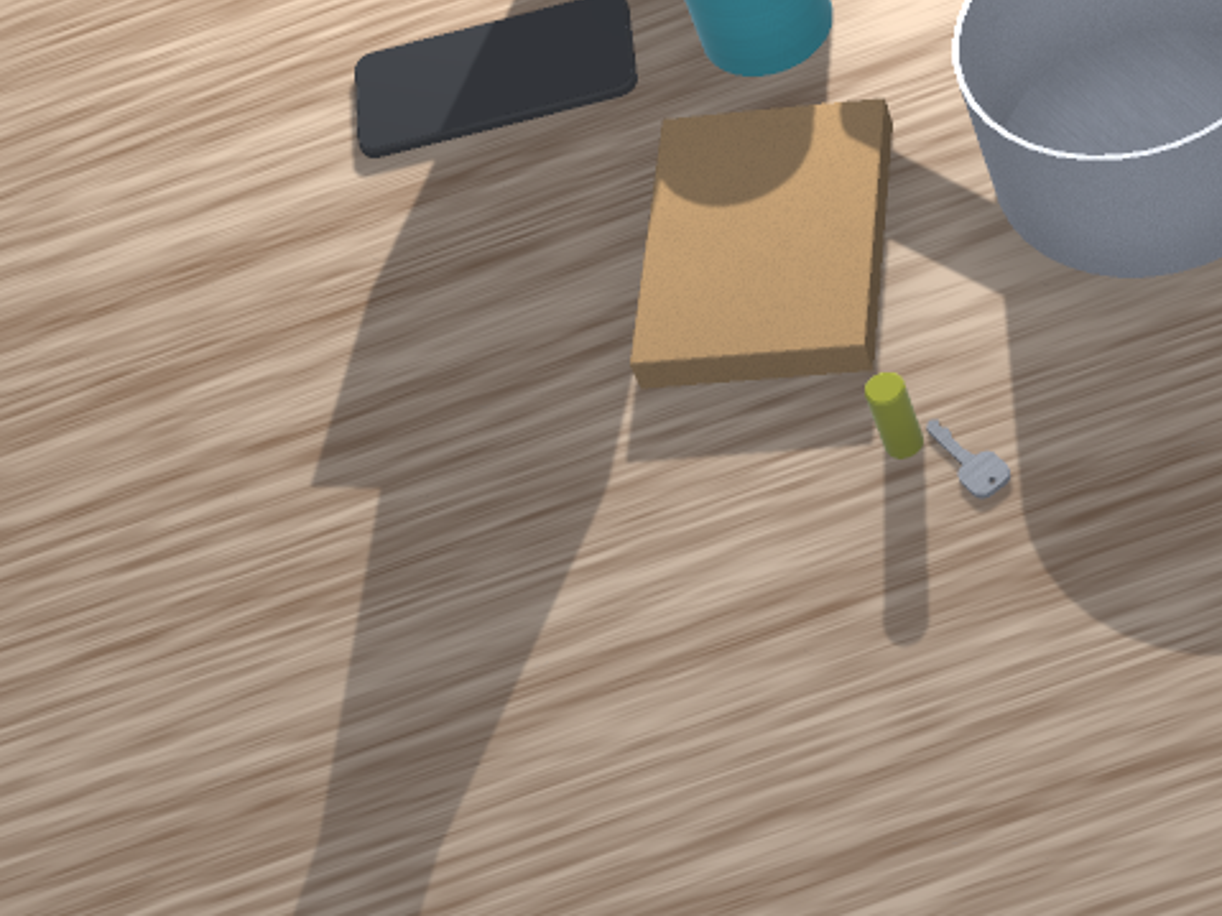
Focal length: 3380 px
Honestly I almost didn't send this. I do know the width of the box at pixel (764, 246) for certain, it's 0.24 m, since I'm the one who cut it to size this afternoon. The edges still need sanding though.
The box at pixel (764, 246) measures 0.24 m across.
